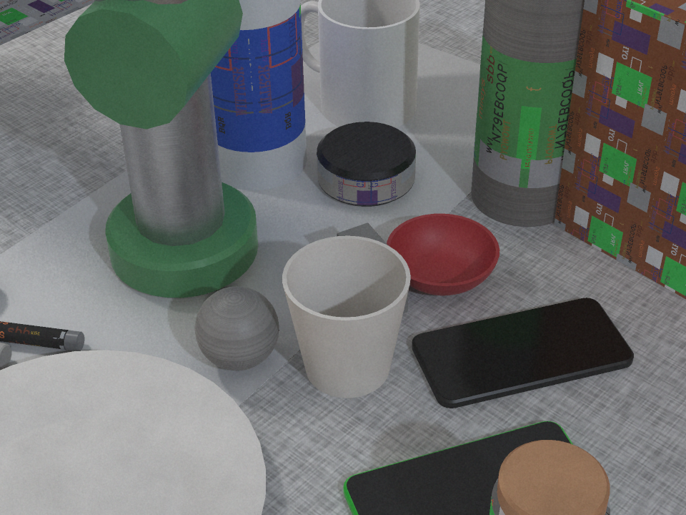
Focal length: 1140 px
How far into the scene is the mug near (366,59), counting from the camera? Approx. 1001mm.
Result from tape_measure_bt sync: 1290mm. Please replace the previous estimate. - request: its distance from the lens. 1290mm.
